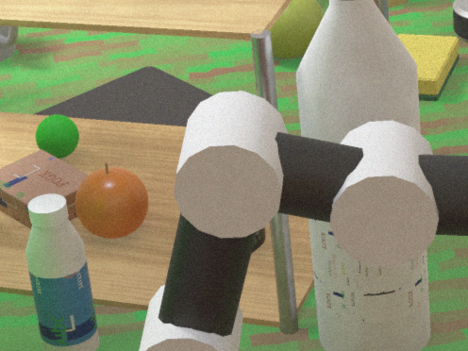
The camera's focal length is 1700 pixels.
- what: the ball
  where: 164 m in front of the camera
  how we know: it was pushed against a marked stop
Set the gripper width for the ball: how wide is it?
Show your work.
164 m can't be right, so I'll go by the picture.
Distance ≈ 164.4 cm
Edge pixels: (38, 126), (77, 144)
Size in pixels = √((77 - 38)² + (144 - 126)²) = 43 px
Actual size = distance · size in pixels / focal length = 164.4 · 43 / 1700 = 4.2 cm
